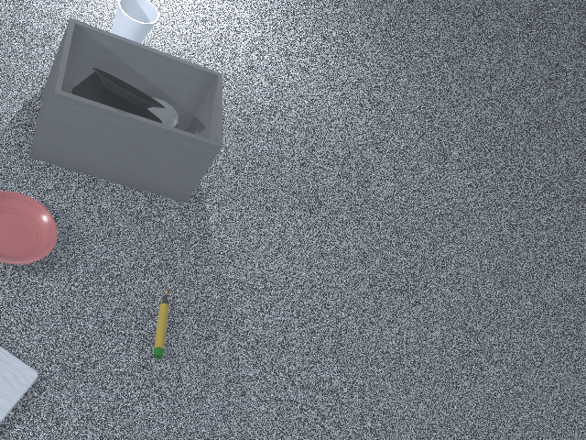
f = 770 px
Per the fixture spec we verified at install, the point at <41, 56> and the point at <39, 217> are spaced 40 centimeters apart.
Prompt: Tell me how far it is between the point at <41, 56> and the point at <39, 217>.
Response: 40 centimeters

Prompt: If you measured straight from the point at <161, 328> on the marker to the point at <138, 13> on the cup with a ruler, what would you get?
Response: about 72 centimeters

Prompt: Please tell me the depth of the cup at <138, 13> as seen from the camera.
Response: about 163 centimeters

